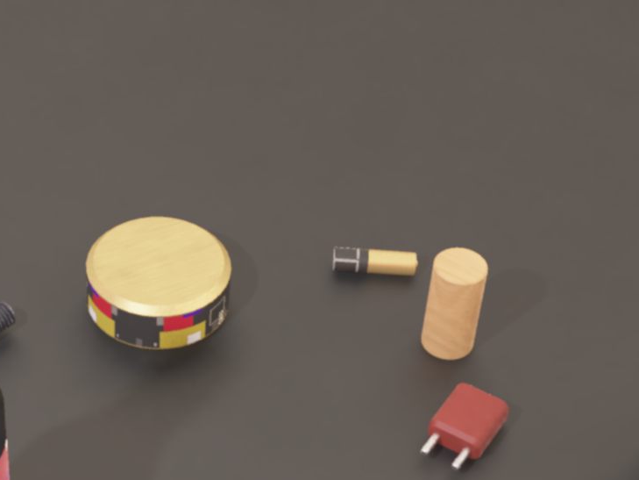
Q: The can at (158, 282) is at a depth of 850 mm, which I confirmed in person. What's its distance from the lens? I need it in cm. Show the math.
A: Distance from the camera ≈ 85.0 cm (as stated)
There's nothing to calculate: the depth is 85.0 cm.
